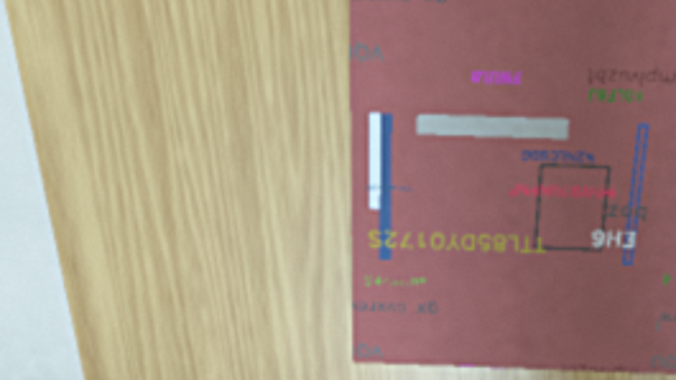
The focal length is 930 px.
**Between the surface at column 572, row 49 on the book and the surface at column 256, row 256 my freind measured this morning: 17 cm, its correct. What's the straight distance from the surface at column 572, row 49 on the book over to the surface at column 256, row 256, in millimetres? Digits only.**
170

